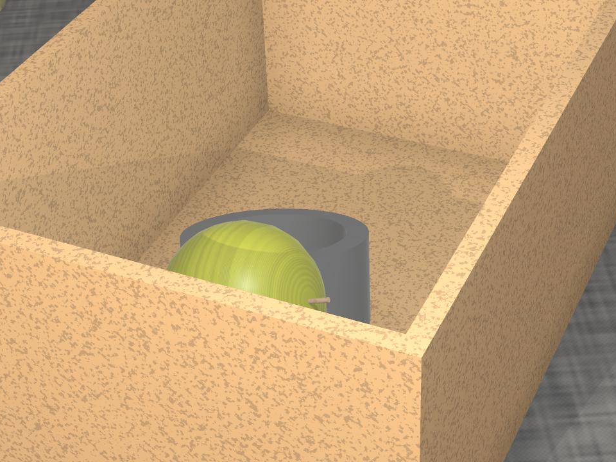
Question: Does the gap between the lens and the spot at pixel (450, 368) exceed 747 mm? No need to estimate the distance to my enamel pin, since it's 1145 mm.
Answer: No

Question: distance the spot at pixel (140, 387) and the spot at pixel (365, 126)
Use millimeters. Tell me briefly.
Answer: Just about 388 mm.

